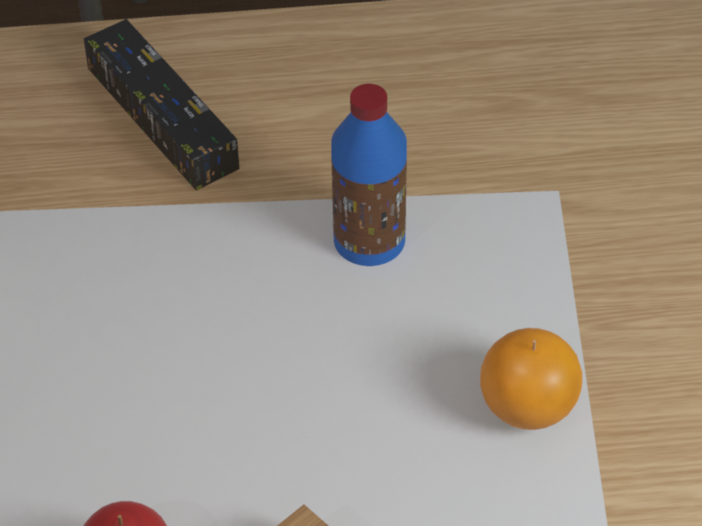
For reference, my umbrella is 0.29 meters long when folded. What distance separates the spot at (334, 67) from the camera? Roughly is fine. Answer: 1.9 meters, roughly.
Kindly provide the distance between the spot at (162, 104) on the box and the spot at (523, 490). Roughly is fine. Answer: roughly 0.5 meters
